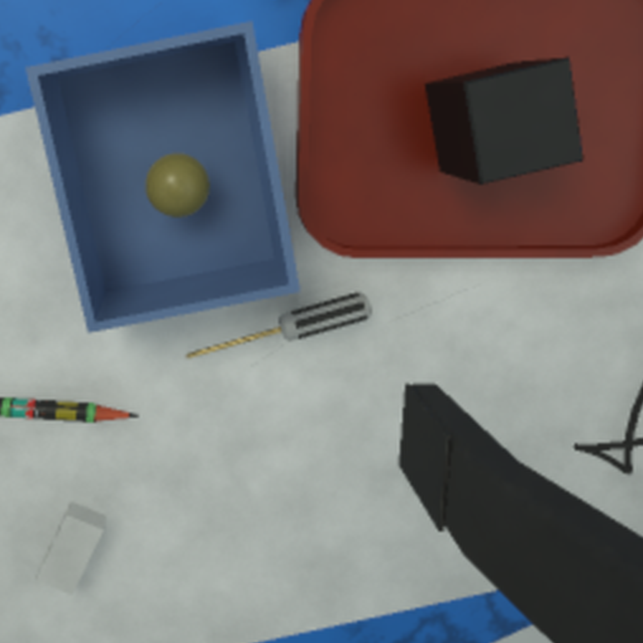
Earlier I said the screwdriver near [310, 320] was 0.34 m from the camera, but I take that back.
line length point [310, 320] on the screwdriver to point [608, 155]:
0.237 m
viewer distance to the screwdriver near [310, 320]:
0.454 m
